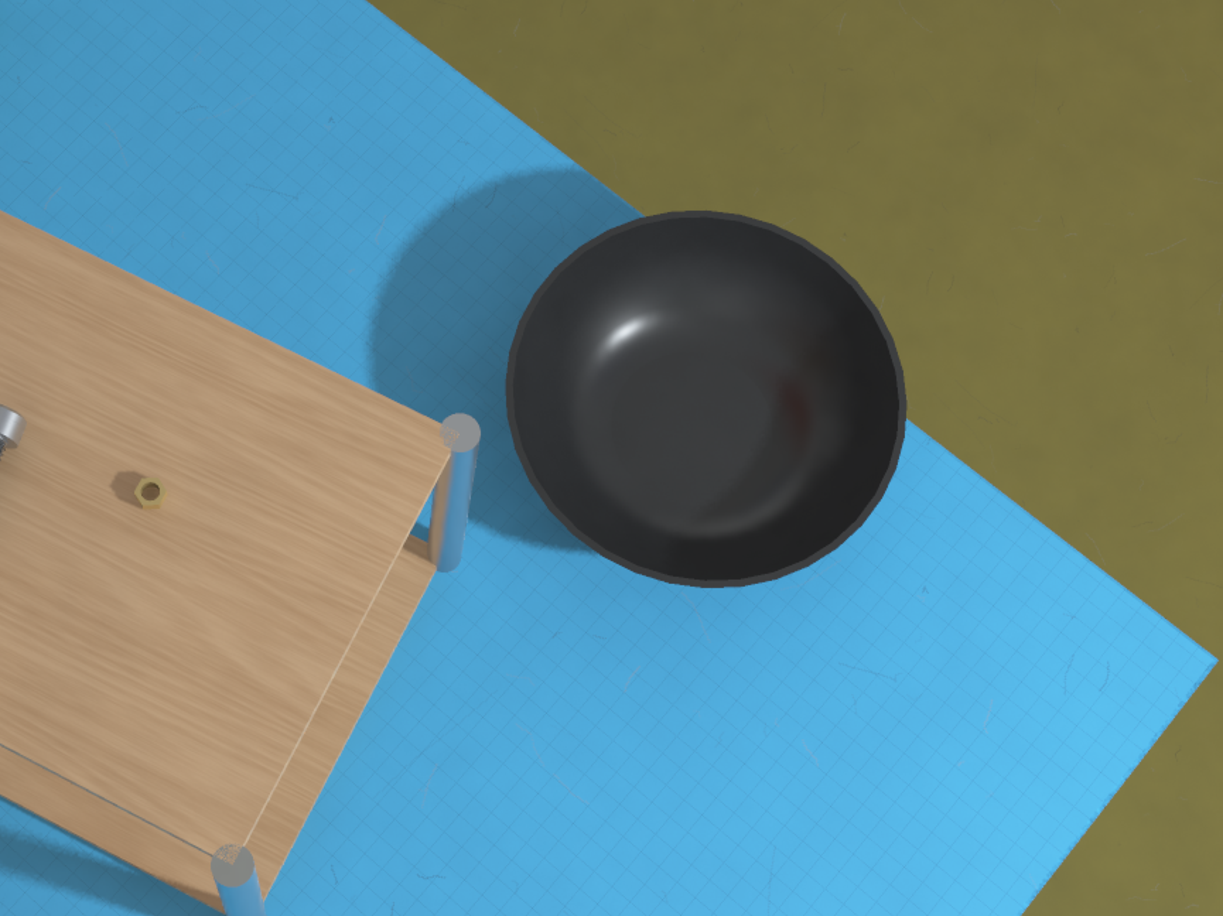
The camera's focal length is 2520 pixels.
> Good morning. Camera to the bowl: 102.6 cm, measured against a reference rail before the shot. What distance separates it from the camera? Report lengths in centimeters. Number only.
102.6
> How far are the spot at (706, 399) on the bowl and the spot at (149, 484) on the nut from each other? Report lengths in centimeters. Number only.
27.7
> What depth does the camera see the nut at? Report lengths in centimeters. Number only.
85.4
